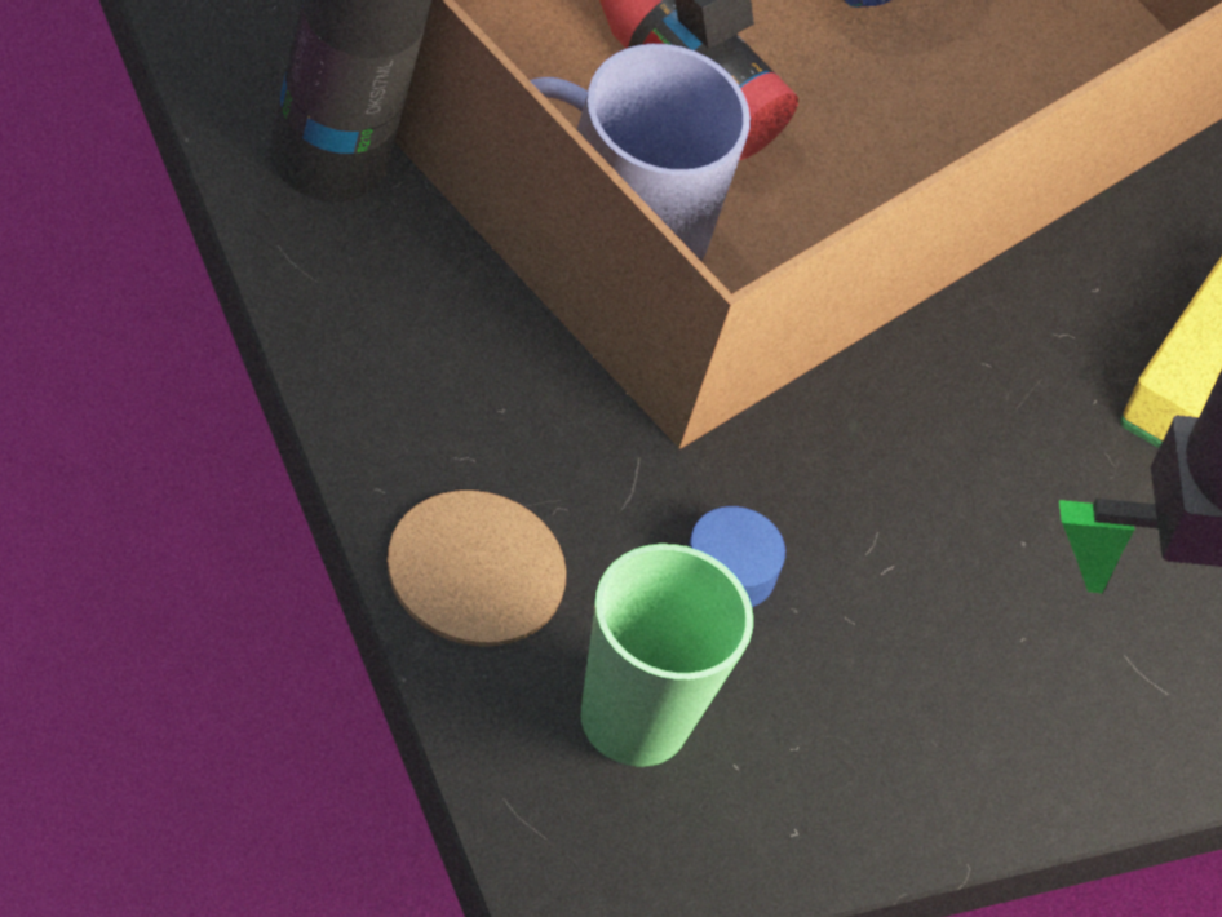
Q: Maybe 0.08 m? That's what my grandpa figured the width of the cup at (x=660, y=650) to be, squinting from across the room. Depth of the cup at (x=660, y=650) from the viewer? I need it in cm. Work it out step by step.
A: Real size ≈ 6.6 cm
Opposite edges: (590, 646), (733, 666)
Size in pixels = √((733 − 590)² + (666 − 646)²) = 144 px
Focal length ≈ 5550 px
Depth = focal length × real size ÷ size in pixels = 5550 × 6.6 ÷ 144 = 254.4 cm
